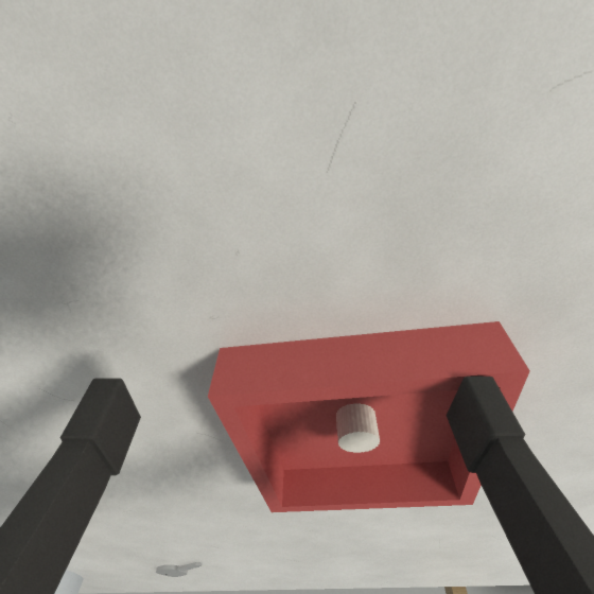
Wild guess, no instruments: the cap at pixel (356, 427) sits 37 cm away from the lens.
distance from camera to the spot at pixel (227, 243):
10 cm.
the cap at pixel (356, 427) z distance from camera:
13 cm.
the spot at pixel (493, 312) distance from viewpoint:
11 cm.
